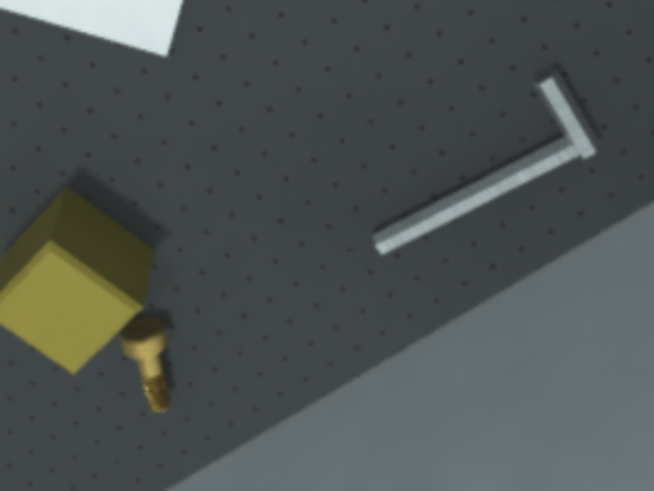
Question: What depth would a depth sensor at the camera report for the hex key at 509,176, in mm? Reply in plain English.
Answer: I'd estimate 345mm.

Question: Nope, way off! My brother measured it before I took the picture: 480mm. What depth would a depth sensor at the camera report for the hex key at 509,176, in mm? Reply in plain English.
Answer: 480mm from the camera.

